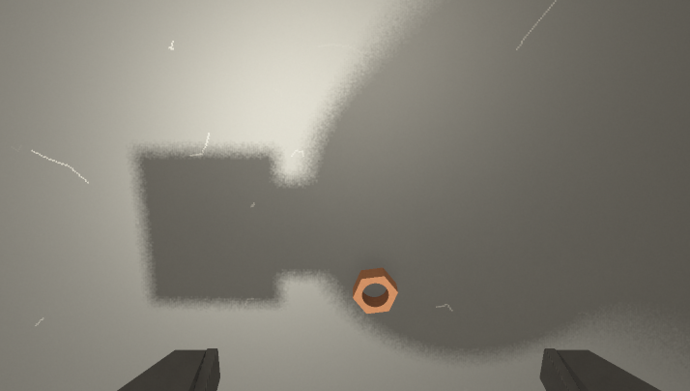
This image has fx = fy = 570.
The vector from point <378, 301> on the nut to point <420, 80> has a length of 0.05 metres.
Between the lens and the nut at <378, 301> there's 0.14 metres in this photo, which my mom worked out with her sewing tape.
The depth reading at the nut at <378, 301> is 0.14 metres.
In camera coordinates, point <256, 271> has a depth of 0.14 metres.
